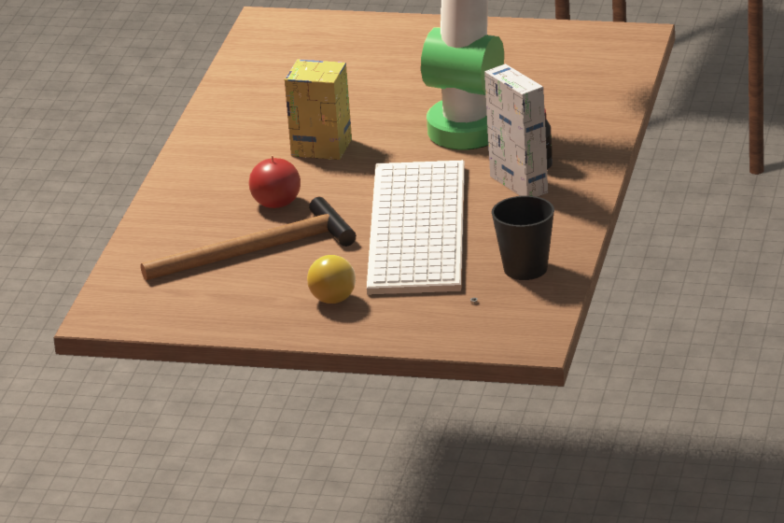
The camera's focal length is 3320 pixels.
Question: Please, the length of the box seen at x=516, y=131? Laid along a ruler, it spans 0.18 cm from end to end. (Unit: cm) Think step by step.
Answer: 0.18 cm can't be right, so I'll go by the picture.
Distance from the camera ~ 476.2 cm
Opposite edges: (513, 69), (520, 195)
Size in the image = sqrt((520 - 513)**2 + (195 - 69)**2) = 126 px
Physical size = distance from the camera * size in the image / focal length = 476.2 * 126 / 3320 = 18.1 cm
